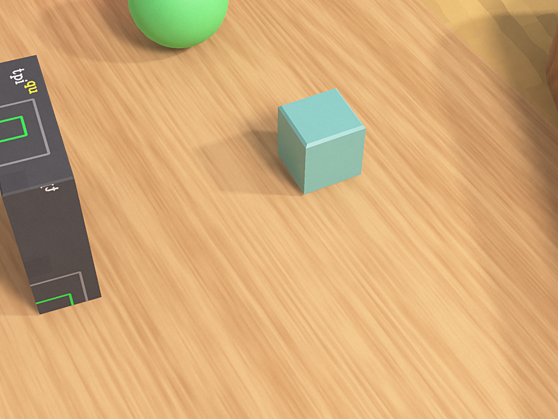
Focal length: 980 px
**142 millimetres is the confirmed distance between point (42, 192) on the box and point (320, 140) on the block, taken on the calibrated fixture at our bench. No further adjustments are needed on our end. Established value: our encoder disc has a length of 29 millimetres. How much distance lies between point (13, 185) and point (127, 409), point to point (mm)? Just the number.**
107

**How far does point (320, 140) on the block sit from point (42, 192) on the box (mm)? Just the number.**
142

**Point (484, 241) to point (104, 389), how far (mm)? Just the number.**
194

